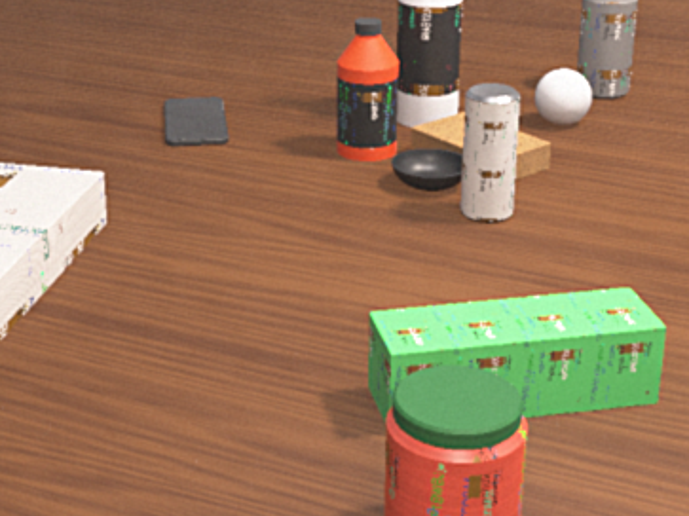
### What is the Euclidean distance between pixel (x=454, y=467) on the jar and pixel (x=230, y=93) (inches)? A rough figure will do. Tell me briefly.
Somewhere around 39 in.

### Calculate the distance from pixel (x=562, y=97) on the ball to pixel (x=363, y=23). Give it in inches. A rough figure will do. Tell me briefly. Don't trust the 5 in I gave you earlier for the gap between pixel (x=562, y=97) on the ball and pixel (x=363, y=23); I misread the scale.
Close to 11 in.

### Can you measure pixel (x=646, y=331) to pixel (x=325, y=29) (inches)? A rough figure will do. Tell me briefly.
I'd say 43 in.

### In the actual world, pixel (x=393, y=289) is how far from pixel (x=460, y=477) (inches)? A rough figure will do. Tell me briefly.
Roughly 16 in in a straight line.

